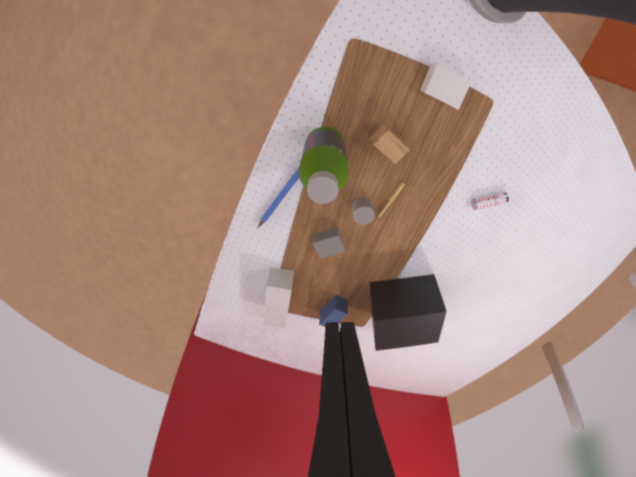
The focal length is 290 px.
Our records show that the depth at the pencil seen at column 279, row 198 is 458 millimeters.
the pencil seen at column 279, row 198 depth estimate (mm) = 458
